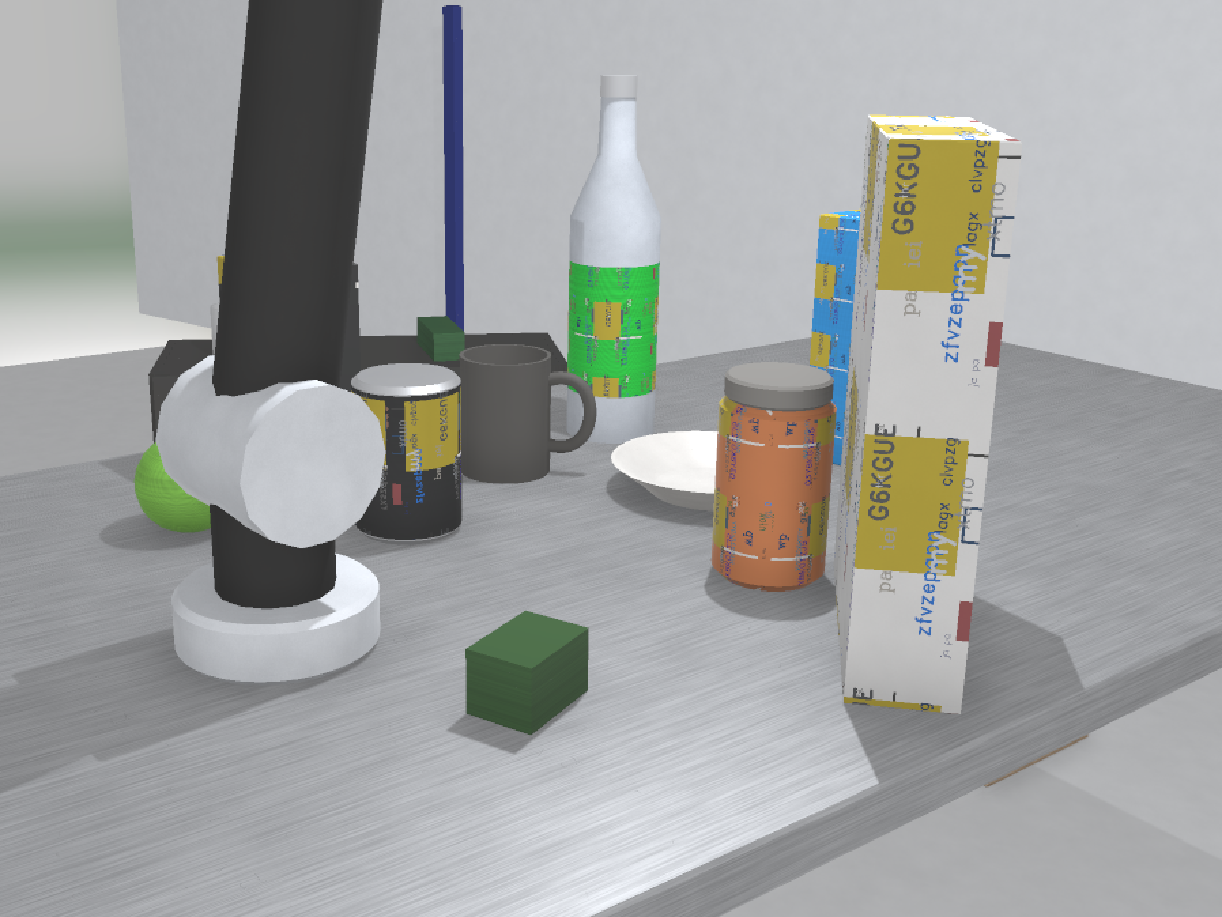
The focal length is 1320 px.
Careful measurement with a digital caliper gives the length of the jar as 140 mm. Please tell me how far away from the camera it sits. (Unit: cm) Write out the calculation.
Actual size = 14.0 cm (from the question)
Opposite edges: (768, 591), (780, 363)
Size in pixels = √((780 − 768)² + (591 − 363)²) = 228 px
Depth = focal length × actual size / size in pixels = 1320 × 14.0 / 228 = 81.1 cm
